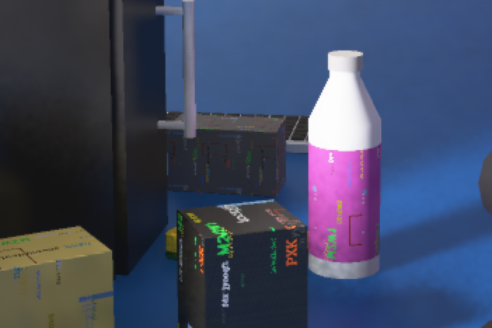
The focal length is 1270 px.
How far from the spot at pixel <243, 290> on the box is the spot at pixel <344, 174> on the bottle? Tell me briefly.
They're about 220 millimeters apart.
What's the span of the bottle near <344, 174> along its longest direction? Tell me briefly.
Estimated 196 millimeters.
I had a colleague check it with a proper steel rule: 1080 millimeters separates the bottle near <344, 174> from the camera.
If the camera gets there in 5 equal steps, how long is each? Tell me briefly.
It works out to 216 millimeters.
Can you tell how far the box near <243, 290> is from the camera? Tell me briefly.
Depth: 891 millimeters.
